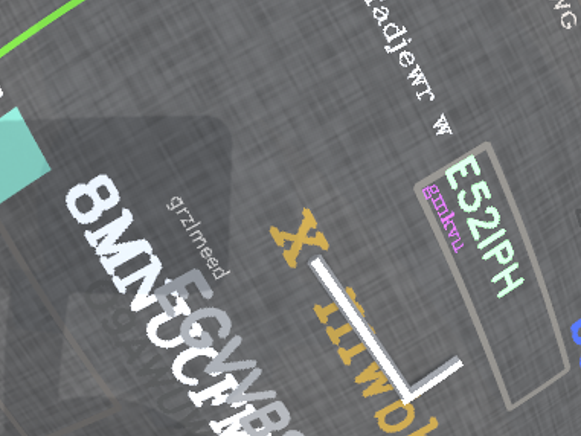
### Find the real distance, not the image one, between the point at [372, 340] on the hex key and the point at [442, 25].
Approximately 3.4 inches

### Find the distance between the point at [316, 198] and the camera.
Approximately 5.2 inches

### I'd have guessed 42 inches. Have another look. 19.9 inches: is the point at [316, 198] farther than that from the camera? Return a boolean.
False

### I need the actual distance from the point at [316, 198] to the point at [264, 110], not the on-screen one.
Approximately 1 inch

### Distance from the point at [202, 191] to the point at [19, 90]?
Approximately 2.2 inches

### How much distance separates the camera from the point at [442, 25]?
Approximately 5 inches

